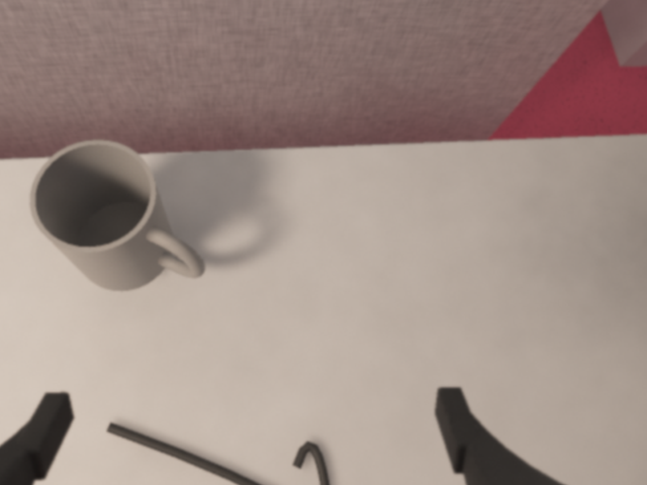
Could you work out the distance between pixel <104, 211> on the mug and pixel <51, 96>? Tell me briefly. About 18 inches, straight-line.
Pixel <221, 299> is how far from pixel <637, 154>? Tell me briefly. Looks like 15 inches.
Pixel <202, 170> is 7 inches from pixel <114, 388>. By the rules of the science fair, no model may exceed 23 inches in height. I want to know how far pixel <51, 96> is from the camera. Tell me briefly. It's 31 inches away.
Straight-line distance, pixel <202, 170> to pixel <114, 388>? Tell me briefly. 7 inches, as you mentioned.
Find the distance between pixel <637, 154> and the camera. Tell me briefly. 20 inches from the camera.
